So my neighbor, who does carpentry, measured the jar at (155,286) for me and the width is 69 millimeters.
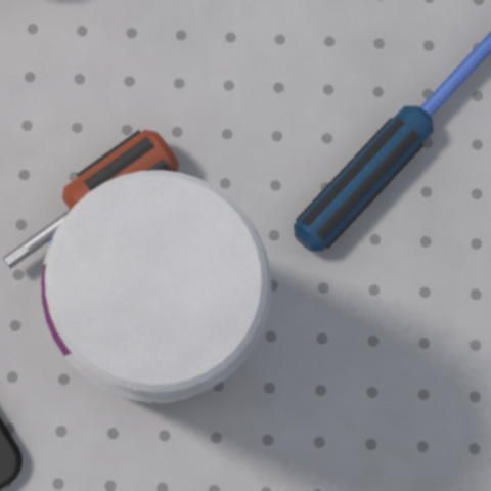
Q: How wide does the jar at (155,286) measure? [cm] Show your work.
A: Real size ~ 6.9 cm (given)
There's nothing to calculate: the width is 6.9 cm.
